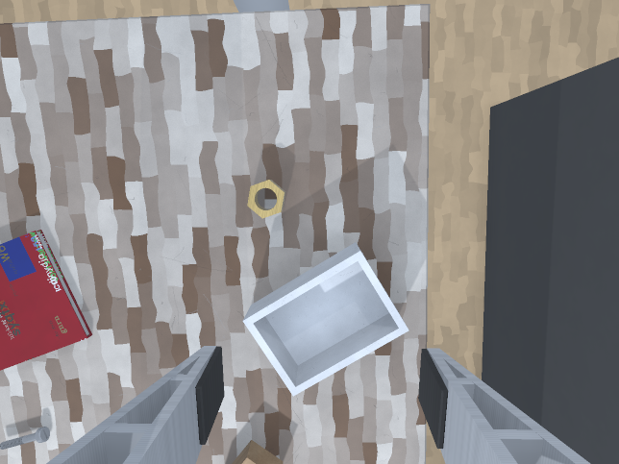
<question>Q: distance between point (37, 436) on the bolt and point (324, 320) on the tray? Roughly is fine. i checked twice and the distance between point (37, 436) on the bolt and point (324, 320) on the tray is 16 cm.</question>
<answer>16 cm</answer>
